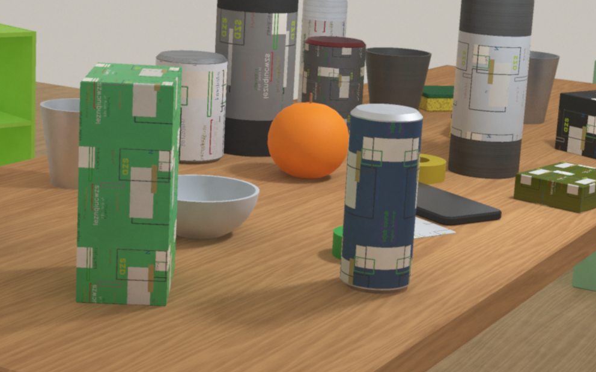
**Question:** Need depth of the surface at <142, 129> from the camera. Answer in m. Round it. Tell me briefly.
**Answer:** About 0.89 m.

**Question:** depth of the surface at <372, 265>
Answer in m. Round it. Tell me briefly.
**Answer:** 0.96 m from the camera.

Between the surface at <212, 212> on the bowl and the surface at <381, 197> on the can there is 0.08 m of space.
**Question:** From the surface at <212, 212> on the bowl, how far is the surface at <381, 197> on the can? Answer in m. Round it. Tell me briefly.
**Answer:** I get 0.08 m.

